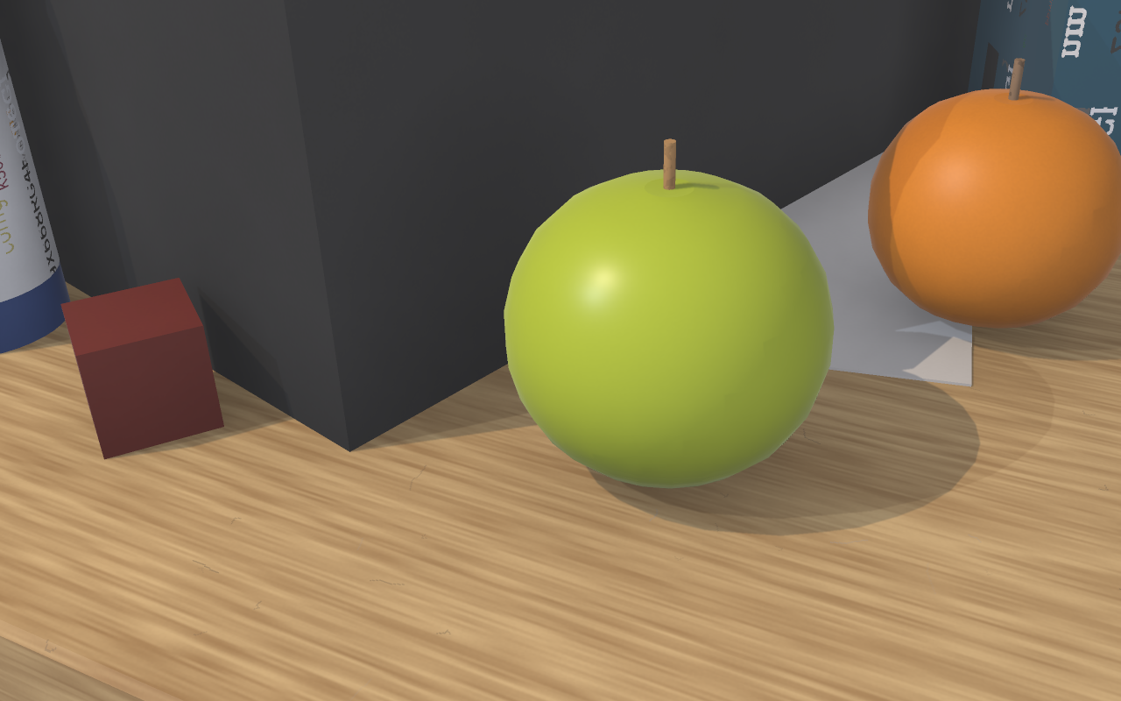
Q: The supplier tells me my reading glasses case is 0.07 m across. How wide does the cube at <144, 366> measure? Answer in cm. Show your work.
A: Distance ~ 28.1 cm
Edge pixels: (82, 381), (207, 347)
Apparent span = sqrt((207 - 82)**2 + (381 - 347)**2) = 130 px
Focal length ~ 1190 px
Physical span = distance * apparent span / focal length = 28.1 * 130 / 1190 = 3.1 cm
